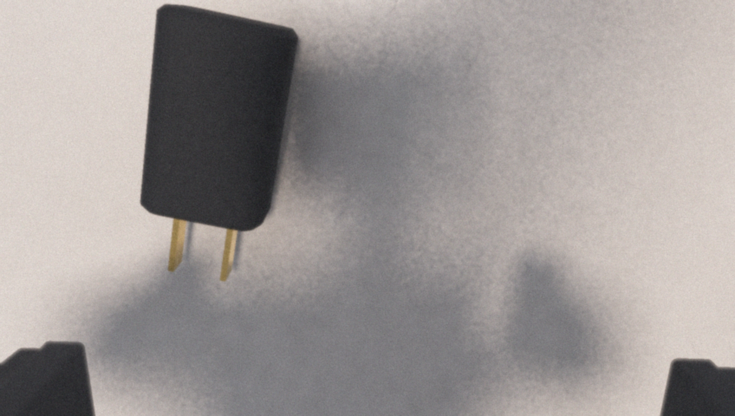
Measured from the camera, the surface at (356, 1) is 13 centimetres away.
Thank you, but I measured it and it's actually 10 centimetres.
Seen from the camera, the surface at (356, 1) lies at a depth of 10 centimetres.
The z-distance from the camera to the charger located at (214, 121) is 9 centimetres.
